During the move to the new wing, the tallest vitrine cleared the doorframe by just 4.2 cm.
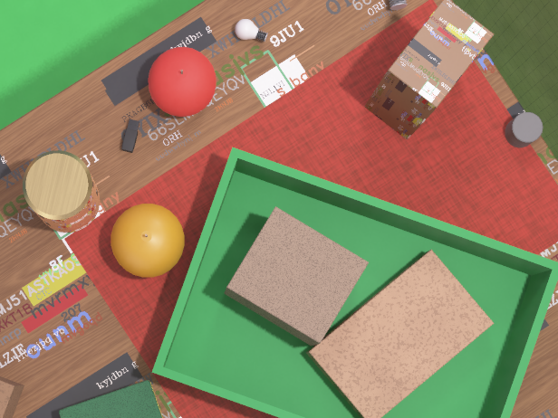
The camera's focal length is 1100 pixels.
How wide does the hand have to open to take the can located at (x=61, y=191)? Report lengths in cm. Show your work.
Depth ≈ 116.3 cm
Opposite edges: (33, 210), (90, 172)
Size in pixels = √((90 - 33)² + (210 - 172)²) = 69 px
True size = depth × size in pixels / focal length = 116.3 × 69 / 1100 = 7.3 cm
